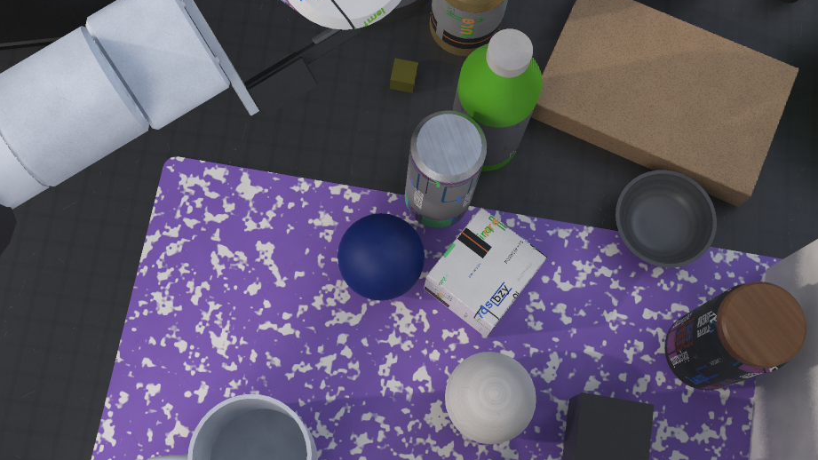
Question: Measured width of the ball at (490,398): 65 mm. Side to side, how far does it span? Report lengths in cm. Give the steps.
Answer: Actual span = 6.5 cm, as given
So the width is 6.5 cm.
